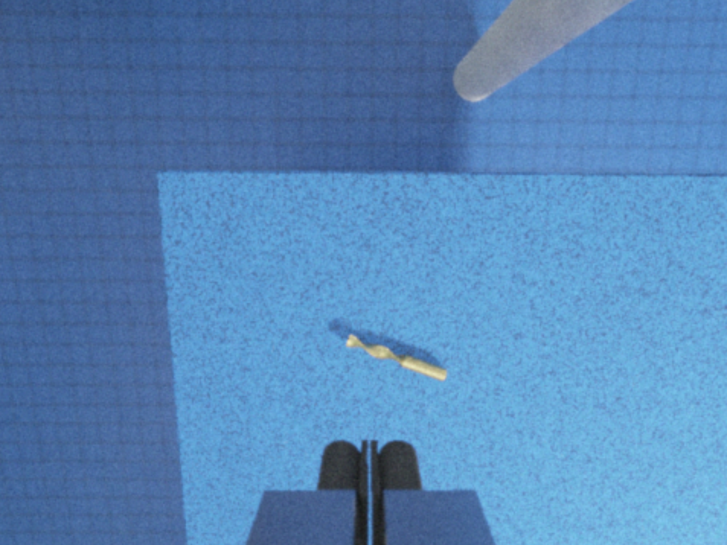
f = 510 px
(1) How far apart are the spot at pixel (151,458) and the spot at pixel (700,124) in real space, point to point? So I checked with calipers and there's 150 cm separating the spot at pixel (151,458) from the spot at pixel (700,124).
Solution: It's 150 cm.
